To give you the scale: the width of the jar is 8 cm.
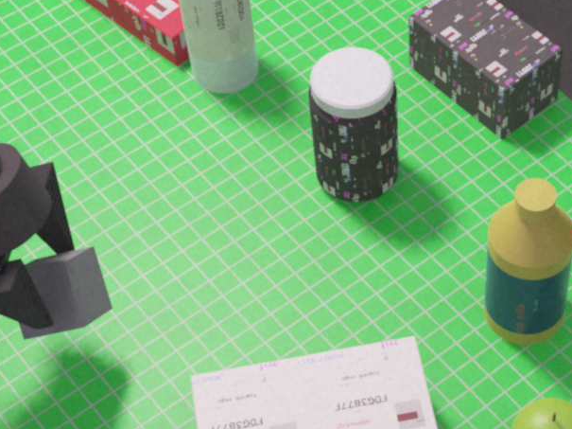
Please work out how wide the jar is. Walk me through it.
True size ≈ 8.0 cm (as stated)
So the width is 8.0 cm.
